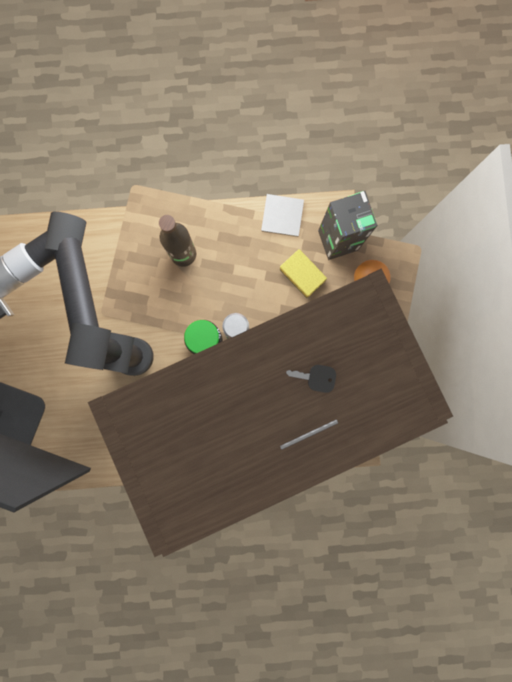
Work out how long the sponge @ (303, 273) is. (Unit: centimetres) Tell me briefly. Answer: 9 cm end to end.
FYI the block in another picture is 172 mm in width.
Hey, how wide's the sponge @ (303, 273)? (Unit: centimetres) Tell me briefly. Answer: roughly 6.4 cm
